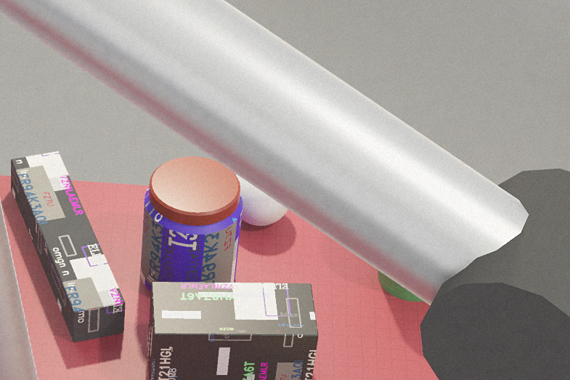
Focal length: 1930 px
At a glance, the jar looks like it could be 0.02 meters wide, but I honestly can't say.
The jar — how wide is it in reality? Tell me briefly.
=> Close to 0.08 meters.
